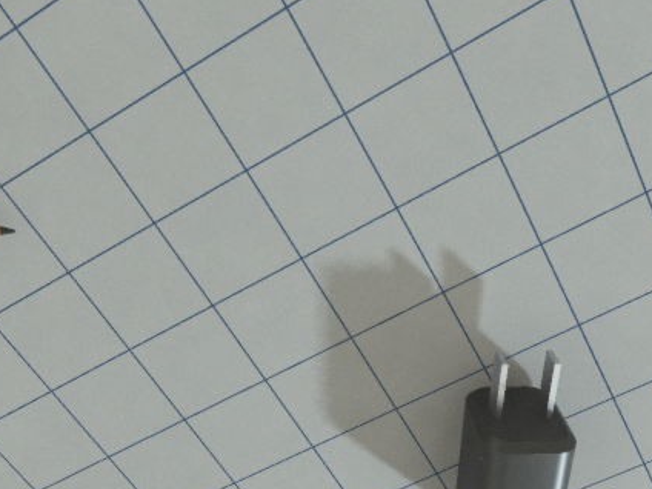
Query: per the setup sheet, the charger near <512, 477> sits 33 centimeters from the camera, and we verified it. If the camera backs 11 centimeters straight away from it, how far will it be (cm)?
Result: Going by the figure you gave, it's 44 centimeters.
